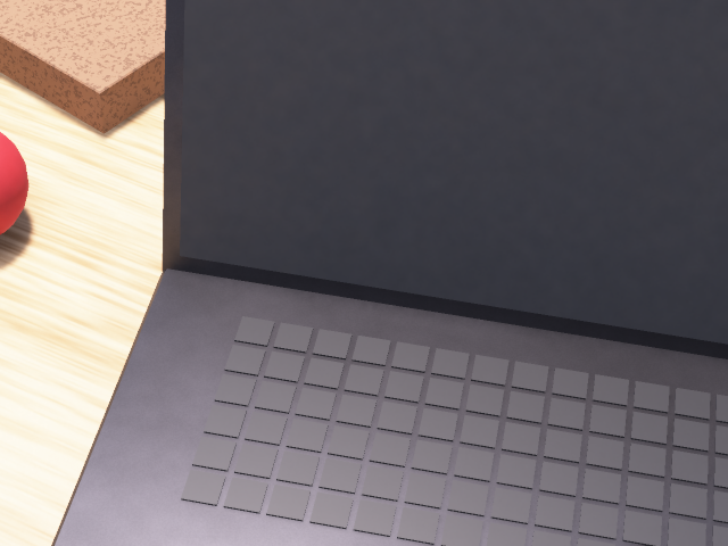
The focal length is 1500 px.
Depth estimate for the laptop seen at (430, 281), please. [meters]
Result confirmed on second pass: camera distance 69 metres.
69 metres can't be right. It looks like about 0.727 metres.
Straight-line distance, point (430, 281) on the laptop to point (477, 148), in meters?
About 0.076 metres
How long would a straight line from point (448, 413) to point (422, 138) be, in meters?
About 0.127 metres
